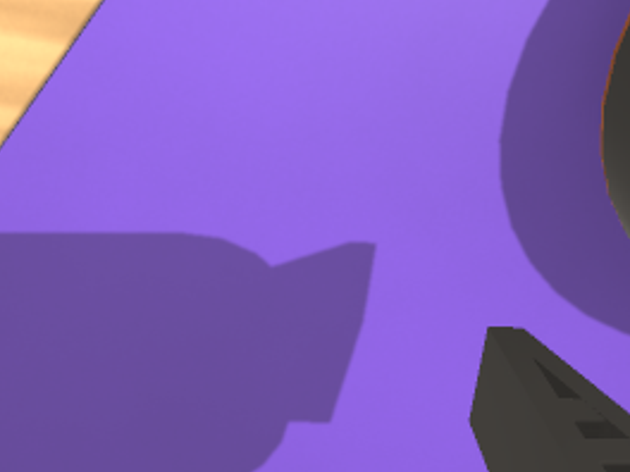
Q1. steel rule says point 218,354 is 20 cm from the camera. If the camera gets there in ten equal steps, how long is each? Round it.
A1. 2 cm.

